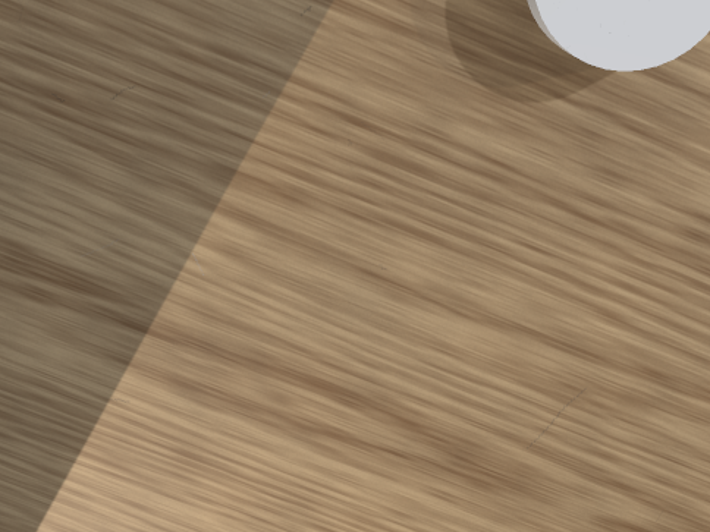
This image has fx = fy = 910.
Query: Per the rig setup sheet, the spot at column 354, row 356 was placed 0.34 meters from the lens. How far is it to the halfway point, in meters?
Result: 0.17 meters
